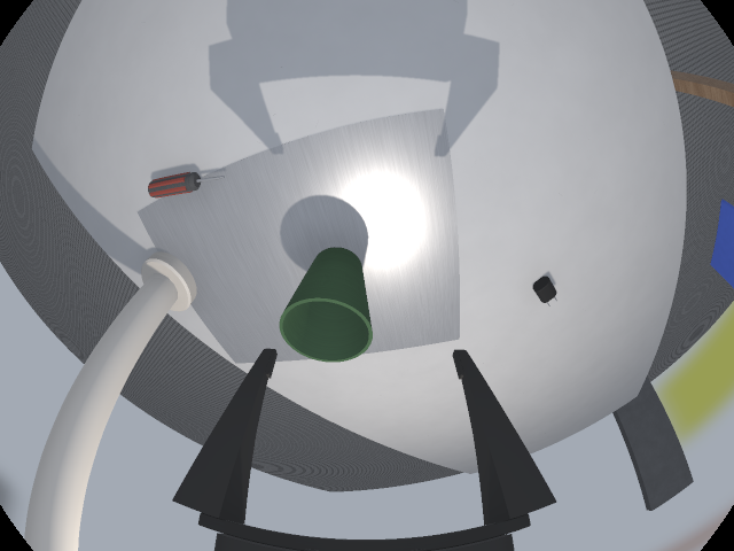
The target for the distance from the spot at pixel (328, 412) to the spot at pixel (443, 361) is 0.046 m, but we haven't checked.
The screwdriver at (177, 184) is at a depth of 0.212 m.
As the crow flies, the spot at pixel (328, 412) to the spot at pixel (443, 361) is 0.27 m.
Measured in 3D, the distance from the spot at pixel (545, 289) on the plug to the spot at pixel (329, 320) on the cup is 0.26 m.
